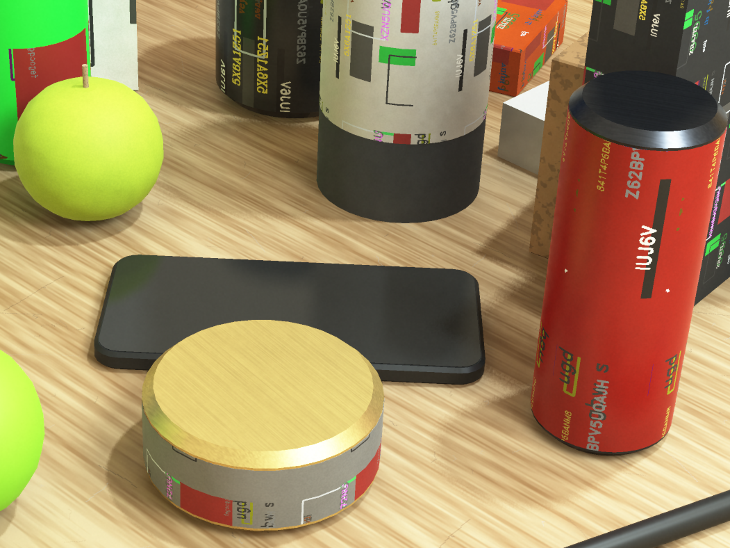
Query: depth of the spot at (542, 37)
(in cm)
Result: 87.2cm
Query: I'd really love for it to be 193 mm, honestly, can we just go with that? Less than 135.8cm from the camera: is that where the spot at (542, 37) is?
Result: yep
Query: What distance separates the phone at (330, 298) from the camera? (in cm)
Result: 67.6cm
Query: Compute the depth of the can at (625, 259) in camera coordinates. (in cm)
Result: 56.2cm
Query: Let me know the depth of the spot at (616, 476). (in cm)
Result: 60.3cm
